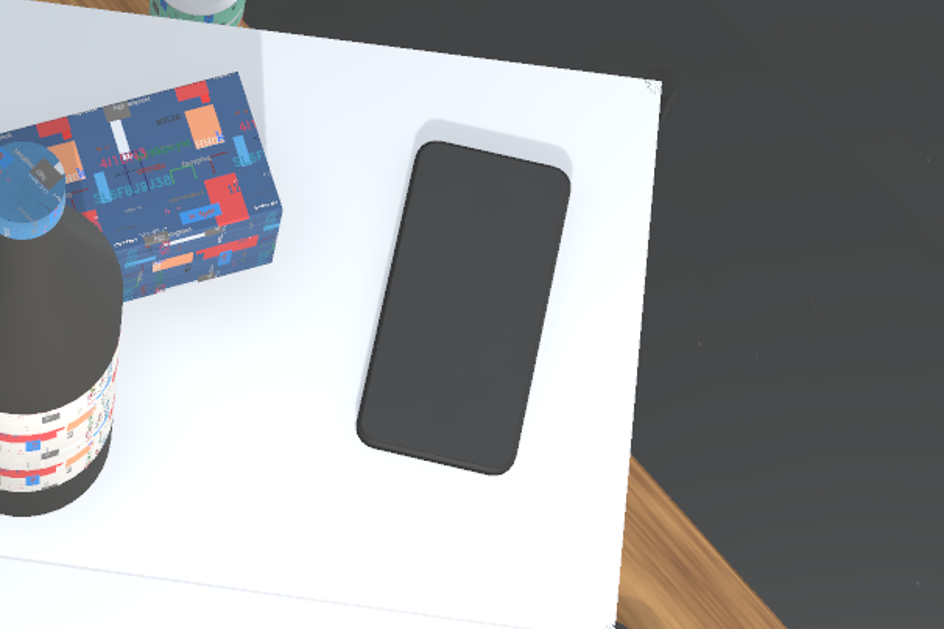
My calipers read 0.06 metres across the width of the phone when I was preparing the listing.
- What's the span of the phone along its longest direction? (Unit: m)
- 0.12 metres
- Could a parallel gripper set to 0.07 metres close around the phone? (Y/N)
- Y
